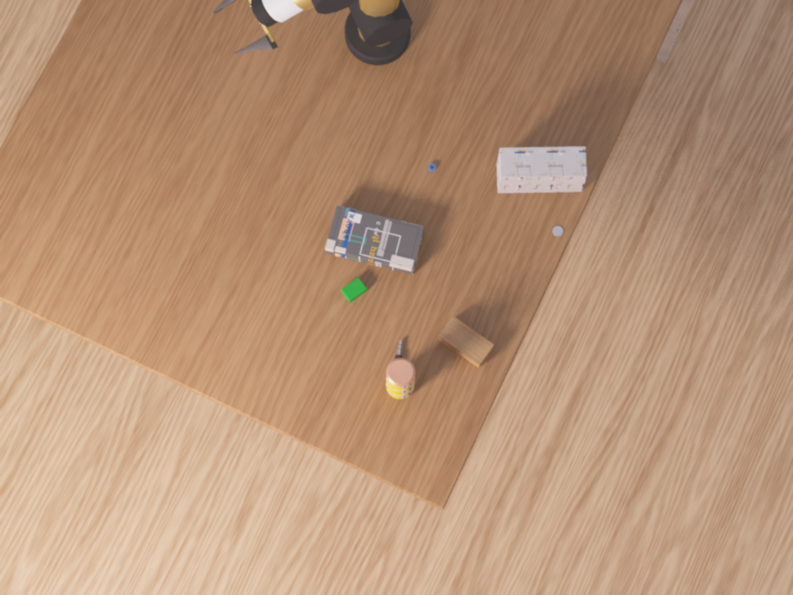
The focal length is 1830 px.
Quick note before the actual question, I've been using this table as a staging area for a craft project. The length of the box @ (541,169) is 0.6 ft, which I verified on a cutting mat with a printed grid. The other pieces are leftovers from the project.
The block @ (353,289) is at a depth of 12.4 ft.
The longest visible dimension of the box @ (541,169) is 0.6 ft.
